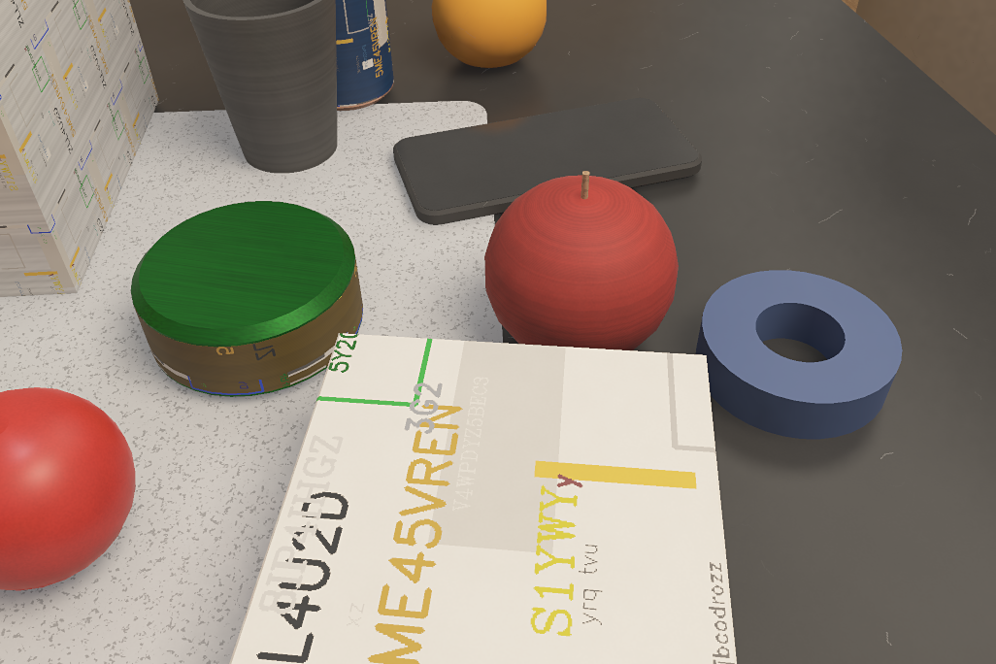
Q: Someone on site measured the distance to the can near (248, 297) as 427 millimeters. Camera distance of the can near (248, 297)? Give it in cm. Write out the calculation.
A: Distance from the camera = 42.7 cm (your figure)
No estimate is needed, so the answer is 42.7 cm.
